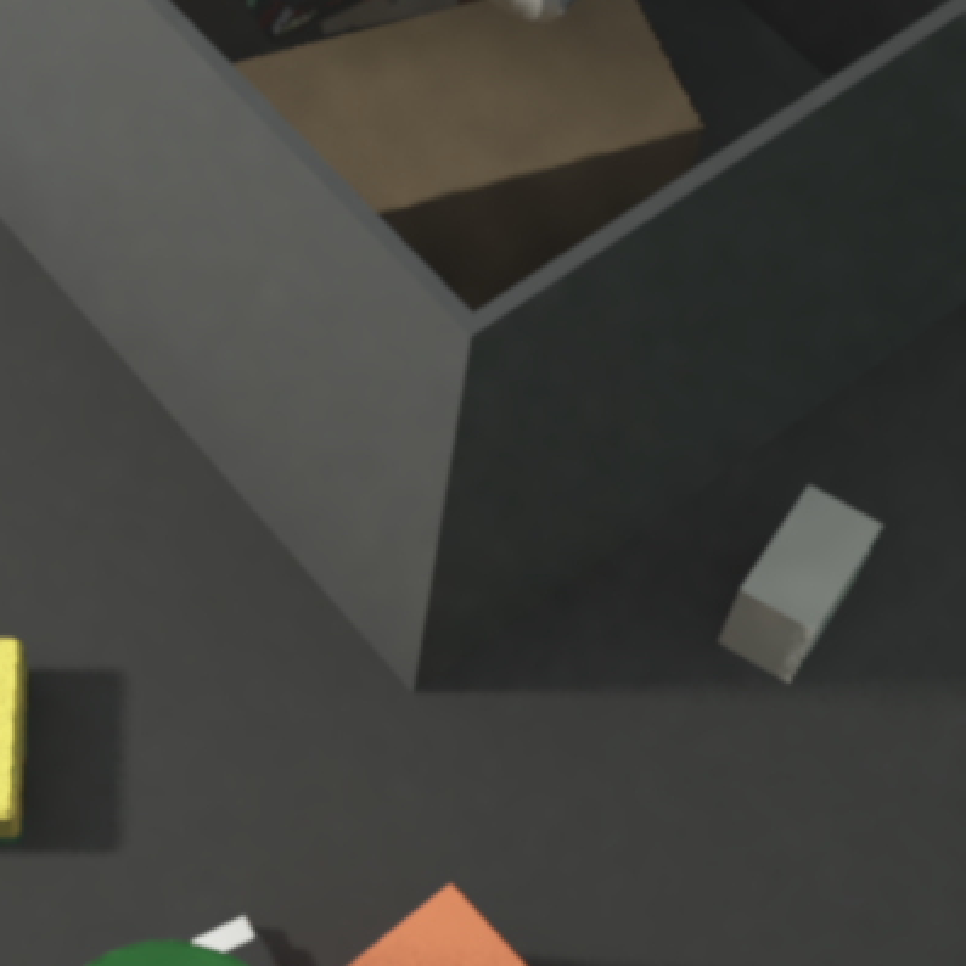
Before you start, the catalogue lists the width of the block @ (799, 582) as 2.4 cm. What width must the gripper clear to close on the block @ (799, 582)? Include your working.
True span ≈ 2.4 cm (your figure)
So the width is 2.4 cm.
